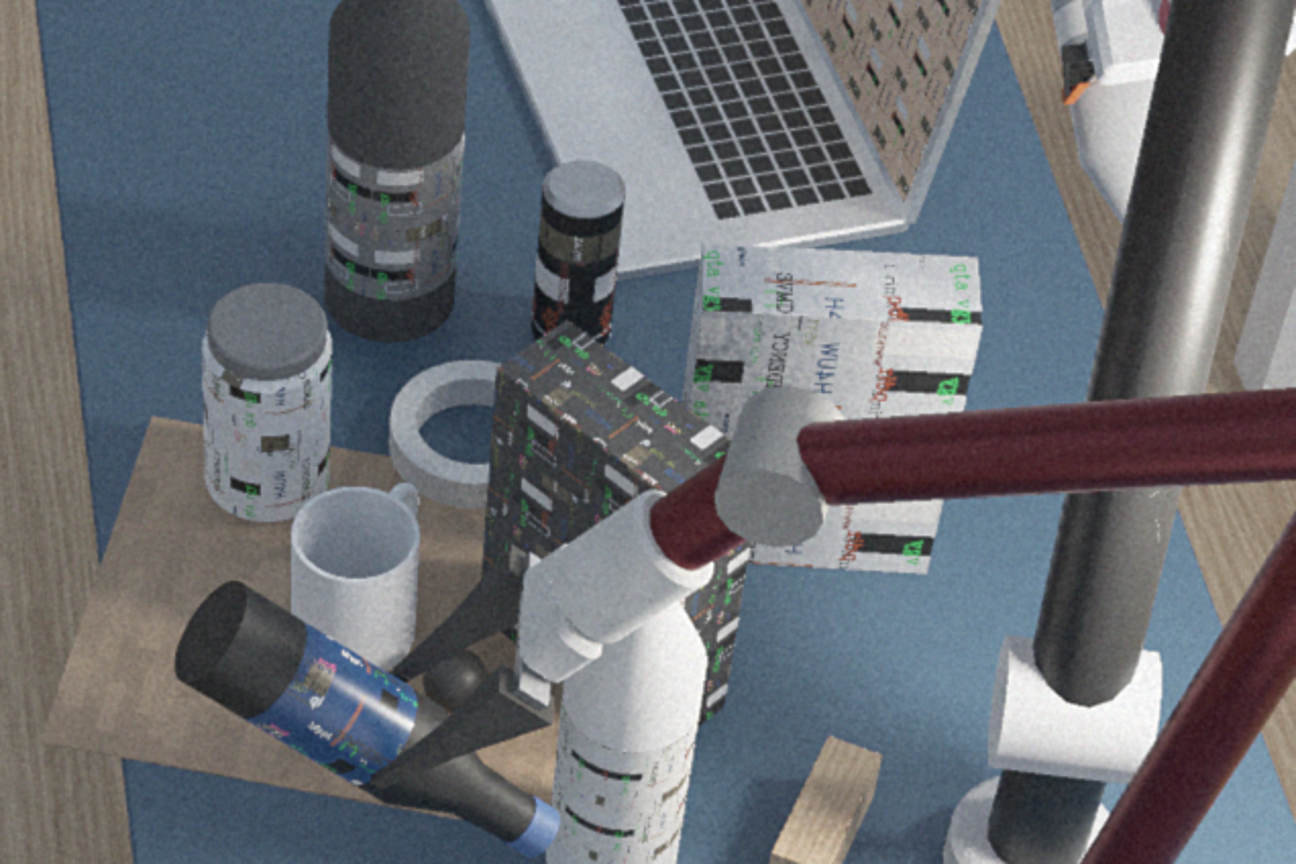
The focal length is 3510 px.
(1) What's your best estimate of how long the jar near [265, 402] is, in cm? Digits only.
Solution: 15
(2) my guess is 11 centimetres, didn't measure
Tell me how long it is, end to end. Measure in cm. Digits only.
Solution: 15
